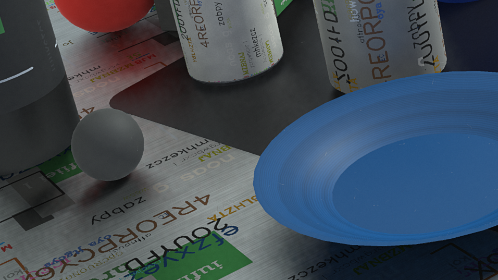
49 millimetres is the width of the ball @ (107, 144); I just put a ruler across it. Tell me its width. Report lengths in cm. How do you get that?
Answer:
Physical size = 4.9 cm, as given
There's nothing to calculate: the width is 4.9 cm.
